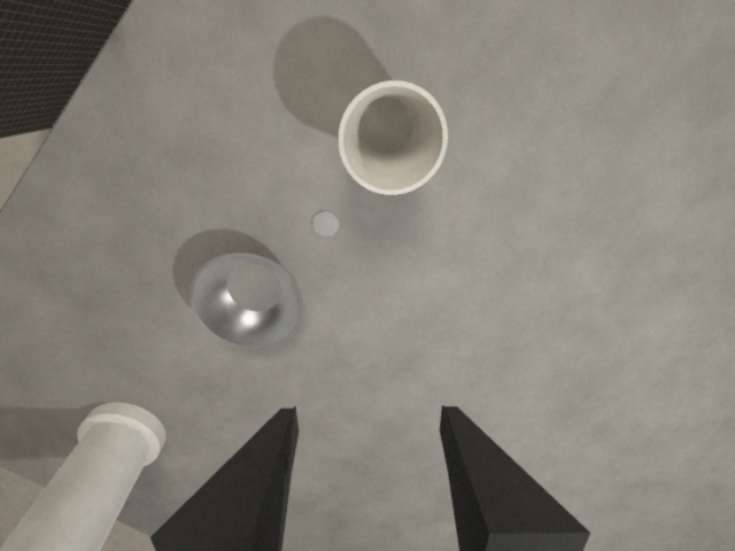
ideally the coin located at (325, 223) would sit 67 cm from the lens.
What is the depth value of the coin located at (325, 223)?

About 36 cm.

